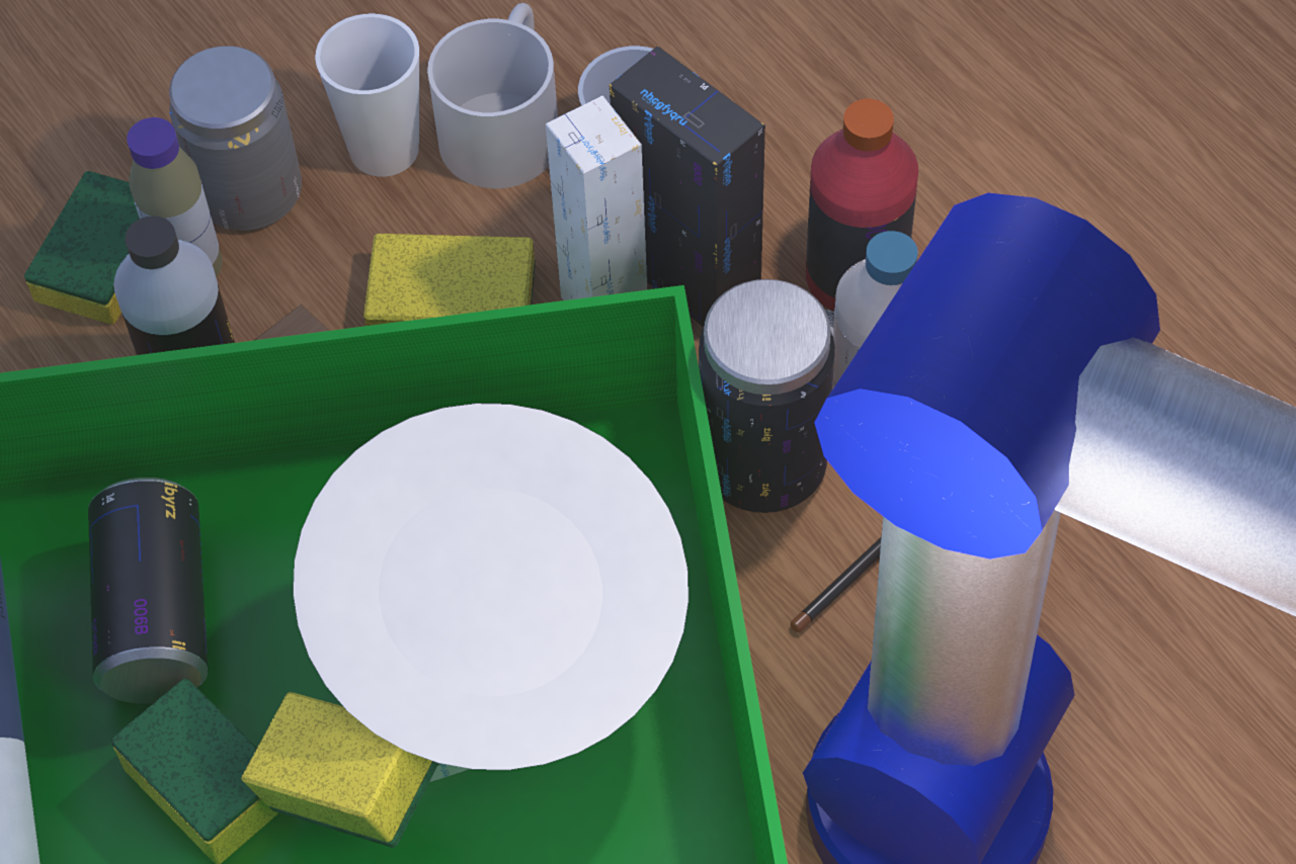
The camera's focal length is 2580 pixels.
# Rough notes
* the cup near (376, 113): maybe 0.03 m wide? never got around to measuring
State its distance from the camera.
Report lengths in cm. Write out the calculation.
Actual size ≈ 5.9 cm
Edges: (328, 95), (418, 95)
Size in the image = 418 - 328 = 90 px
Distance from the camera = focal length · actual size / size in the image = 2580 · 5.9 / 90 = 169.1 cm
